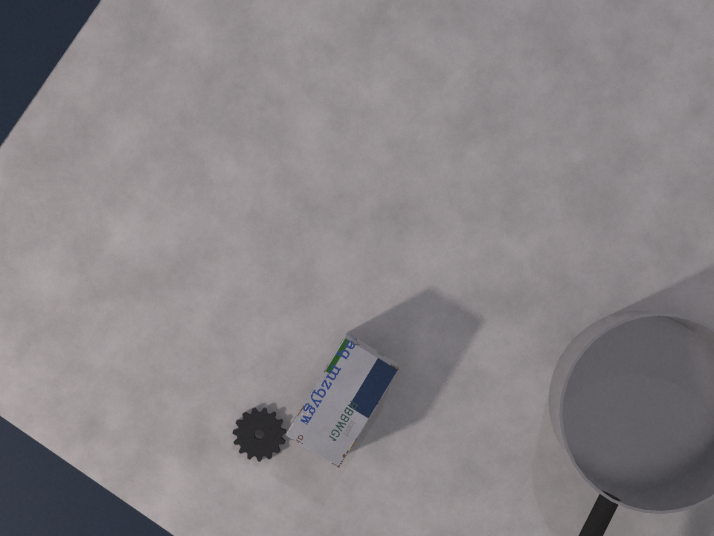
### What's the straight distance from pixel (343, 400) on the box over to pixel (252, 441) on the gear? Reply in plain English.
The straight-line distance between pixel (343, 400) on the box and pixel (252, 441) on the gear is 0.13 metres.

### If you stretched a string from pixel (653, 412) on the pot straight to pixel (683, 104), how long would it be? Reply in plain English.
The direct distance between pixel (653, 412) on the pot and pixel (683, 104) works out to 0.33 metres.

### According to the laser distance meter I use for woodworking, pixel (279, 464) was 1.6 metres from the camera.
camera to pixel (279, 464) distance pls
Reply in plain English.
Seen from the camera, pixel (279, 464) lies at a depth of 1.6 metres.

